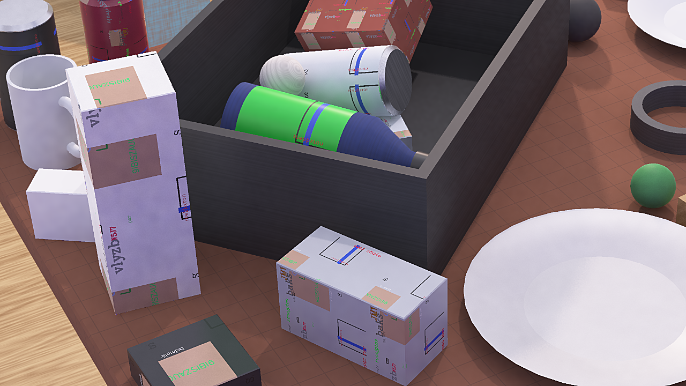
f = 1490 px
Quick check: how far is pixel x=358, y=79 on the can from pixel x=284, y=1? 0.22 metres
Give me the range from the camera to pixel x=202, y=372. 1.13 metres
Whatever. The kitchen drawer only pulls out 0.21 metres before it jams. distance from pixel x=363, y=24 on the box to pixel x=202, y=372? 0.44 metres
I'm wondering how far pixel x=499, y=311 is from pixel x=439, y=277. 0.08 metres
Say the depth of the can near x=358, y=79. 1.37 metres
